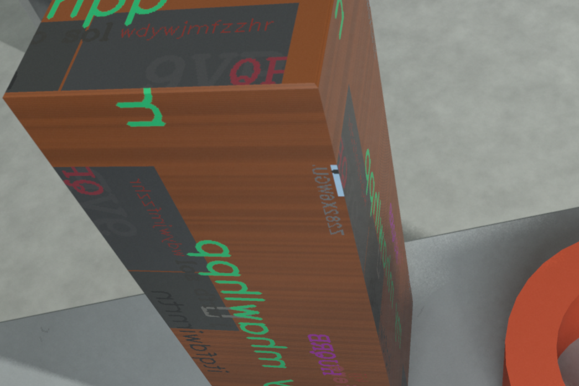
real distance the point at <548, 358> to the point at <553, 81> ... 127.9 cm
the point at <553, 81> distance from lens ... 145 cm
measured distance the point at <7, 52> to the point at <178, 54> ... 185.4 cm
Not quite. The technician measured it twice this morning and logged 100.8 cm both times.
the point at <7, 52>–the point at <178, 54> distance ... 100.8 cm
